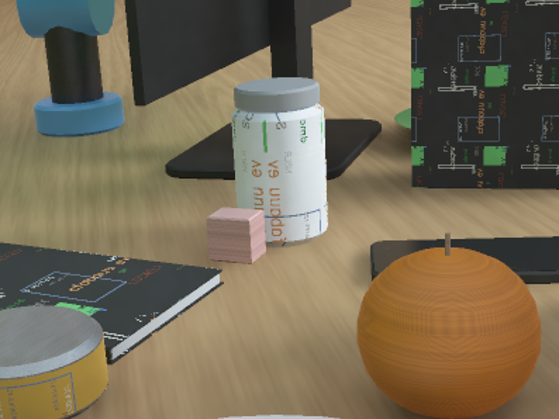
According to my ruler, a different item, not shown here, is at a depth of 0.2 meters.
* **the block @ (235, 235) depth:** 0.67 meters
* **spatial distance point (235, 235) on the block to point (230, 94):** 0.67 meters
